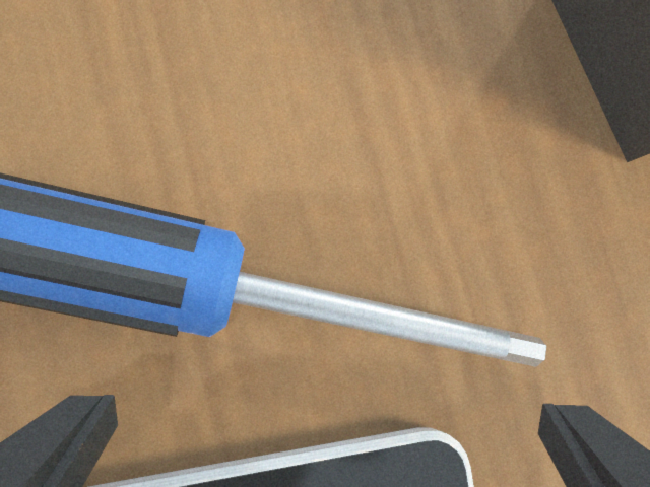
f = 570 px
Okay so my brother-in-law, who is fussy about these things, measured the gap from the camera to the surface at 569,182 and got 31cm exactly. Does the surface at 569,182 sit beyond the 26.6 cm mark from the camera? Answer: yep
